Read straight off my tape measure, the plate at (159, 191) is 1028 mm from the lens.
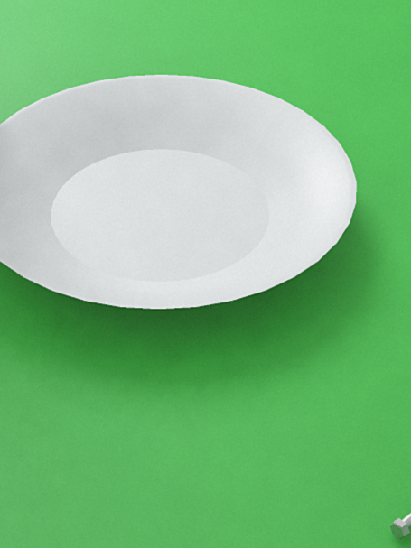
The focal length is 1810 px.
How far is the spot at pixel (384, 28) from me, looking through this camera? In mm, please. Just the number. 1177
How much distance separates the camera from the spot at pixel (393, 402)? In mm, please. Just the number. 903
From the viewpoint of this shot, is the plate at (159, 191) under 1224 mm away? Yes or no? Yes
